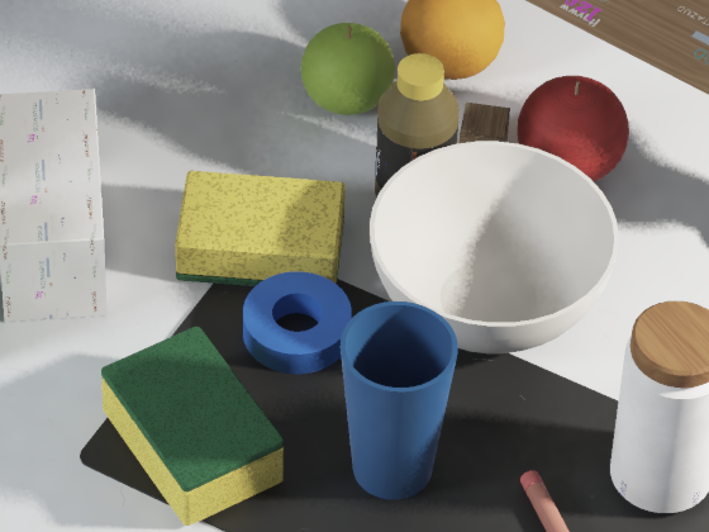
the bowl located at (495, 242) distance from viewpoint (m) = 2.06
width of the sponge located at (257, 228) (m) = 0.07
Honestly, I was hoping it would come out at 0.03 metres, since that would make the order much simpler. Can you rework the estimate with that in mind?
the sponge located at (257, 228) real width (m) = 0.07
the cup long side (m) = 0.12
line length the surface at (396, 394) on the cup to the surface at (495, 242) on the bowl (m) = 0.25
